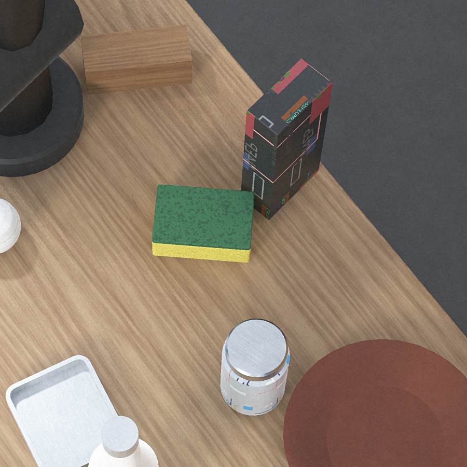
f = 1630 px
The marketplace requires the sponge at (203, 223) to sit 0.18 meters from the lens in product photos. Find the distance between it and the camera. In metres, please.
1.6
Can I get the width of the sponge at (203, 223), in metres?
0.1
